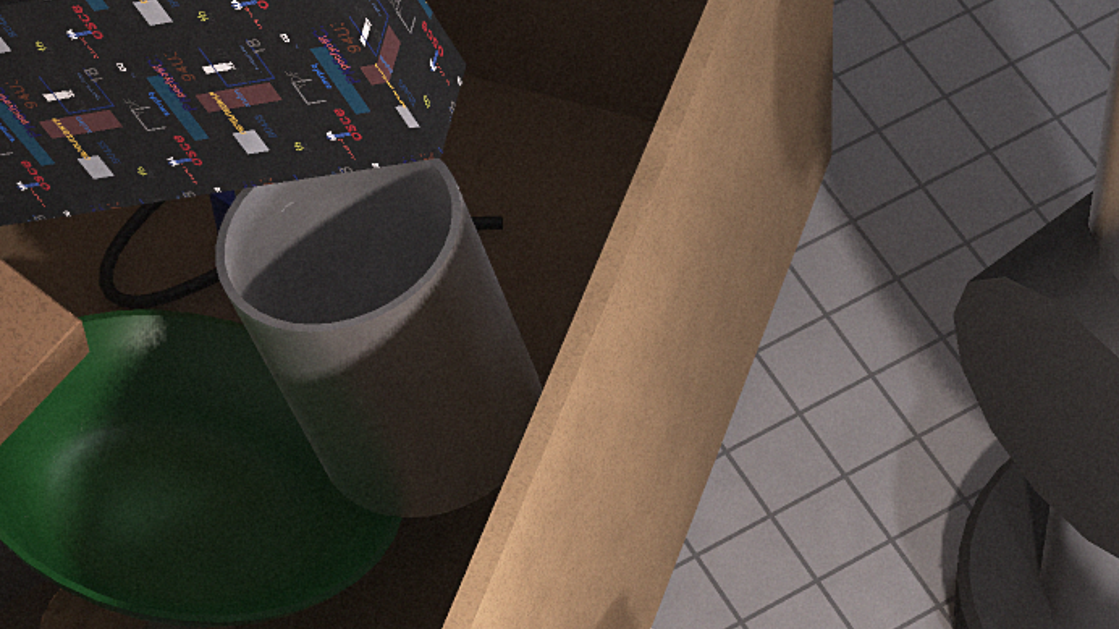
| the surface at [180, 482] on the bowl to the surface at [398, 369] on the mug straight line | 129 mm |
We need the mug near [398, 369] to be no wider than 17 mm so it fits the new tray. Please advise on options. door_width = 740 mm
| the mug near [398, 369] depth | 900 mm |
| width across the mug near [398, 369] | 79 mm |
